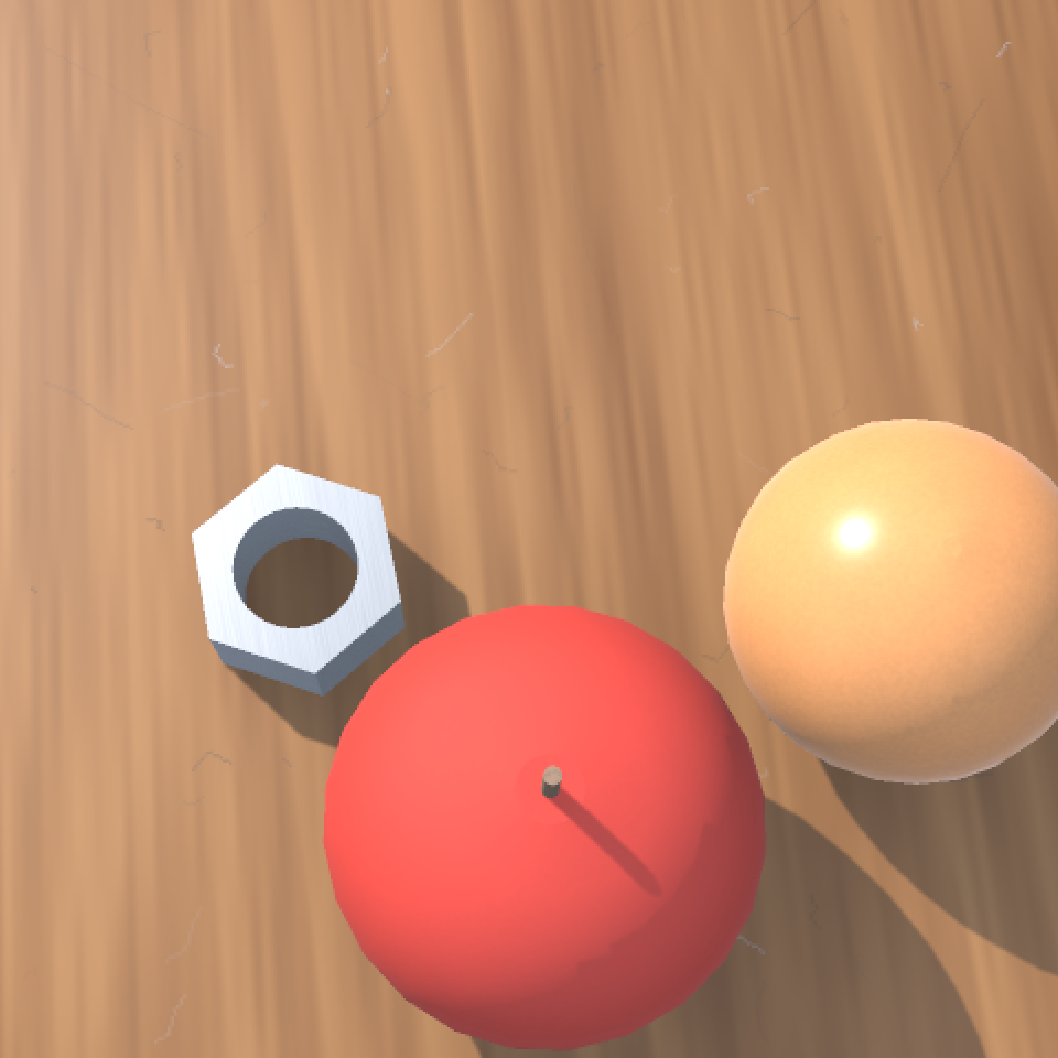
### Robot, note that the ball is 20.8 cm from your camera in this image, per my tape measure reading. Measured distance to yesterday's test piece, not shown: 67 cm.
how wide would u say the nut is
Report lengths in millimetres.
25 millimeters

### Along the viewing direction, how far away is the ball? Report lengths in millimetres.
208 millimeters

